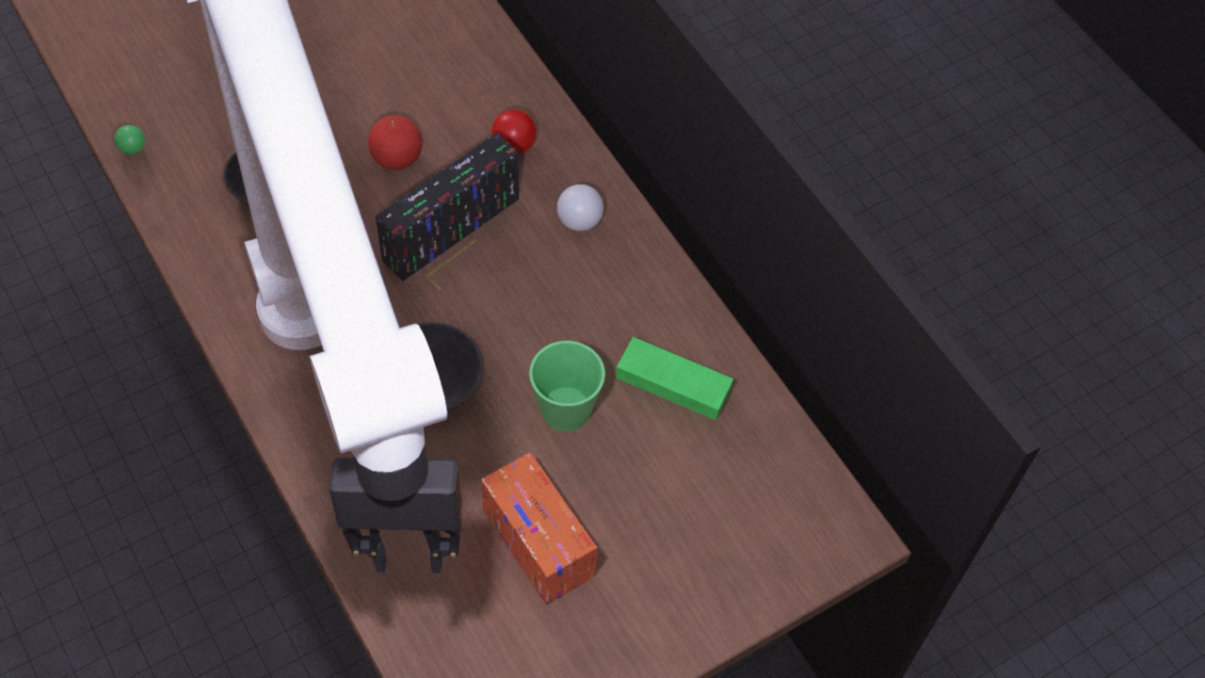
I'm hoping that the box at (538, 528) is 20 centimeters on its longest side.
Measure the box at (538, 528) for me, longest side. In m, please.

Roughly 0.15 metres.

